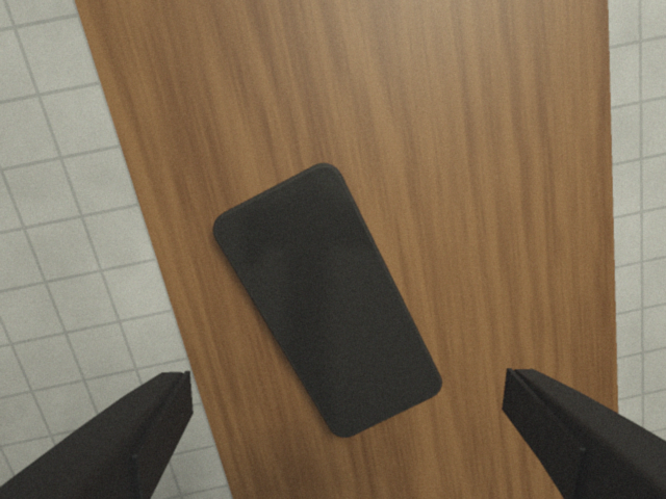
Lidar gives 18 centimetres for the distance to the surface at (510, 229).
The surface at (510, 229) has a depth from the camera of 18 centimetres.
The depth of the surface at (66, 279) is 17 centimetres.
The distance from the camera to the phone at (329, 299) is 17 centimetres.
